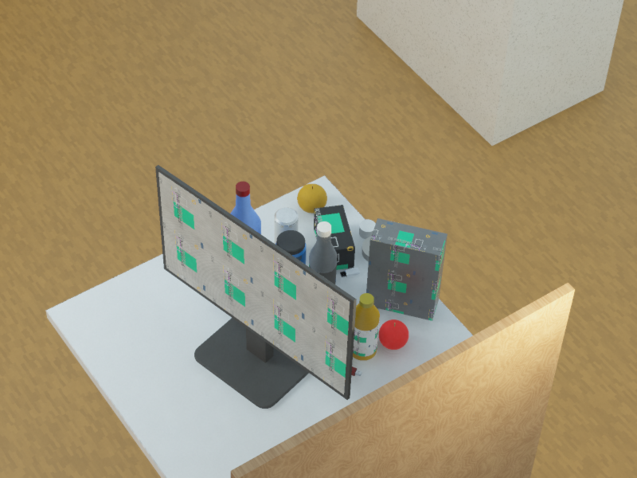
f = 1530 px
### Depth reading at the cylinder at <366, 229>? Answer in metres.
3.48m.

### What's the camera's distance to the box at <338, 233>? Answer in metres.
3.41m.

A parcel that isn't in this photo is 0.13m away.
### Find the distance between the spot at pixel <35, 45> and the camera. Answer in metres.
5.23m.

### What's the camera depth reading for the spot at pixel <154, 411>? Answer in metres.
3.17m.

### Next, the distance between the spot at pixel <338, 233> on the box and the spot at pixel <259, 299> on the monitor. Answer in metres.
0.39m.

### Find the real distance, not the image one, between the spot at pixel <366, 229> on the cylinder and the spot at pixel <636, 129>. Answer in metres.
1.85m.

